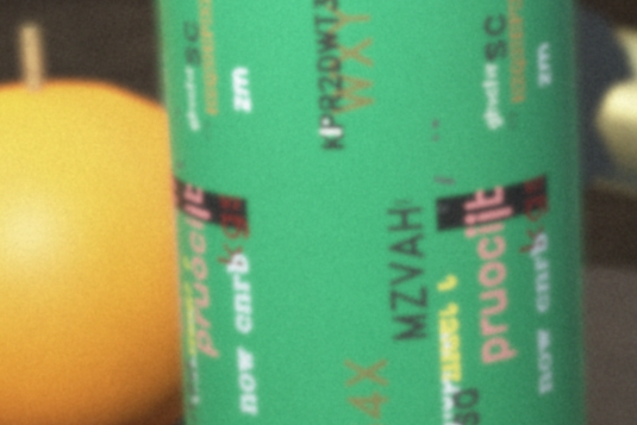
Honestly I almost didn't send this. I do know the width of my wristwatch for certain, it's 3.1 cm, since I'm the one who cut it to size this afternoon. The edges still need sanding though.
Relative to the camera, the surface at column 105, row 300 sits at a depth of 36.8 cm.
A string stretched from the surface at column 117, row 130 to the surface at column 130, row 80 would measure 128.5 cm.
